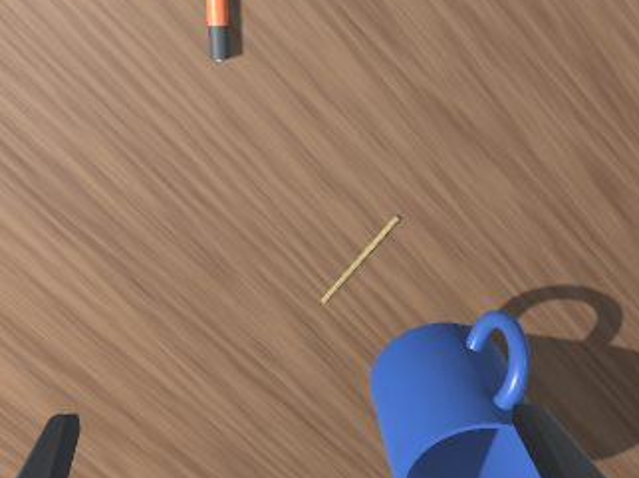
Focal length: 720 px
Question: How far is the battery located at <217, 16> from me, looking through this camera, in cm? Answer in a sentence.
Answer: The battery located at <217, 16> sits about 35 cm away.

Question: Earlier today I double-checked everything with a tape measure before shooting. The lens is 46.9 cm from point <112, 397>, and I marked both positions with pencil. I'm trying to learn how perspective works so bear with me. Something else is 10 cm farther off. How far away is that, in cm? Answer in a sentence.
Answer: It works out to 56.9 cm.

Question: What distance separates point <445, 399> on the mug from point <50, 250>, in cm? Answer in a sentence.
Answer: I get 23.8 cm.

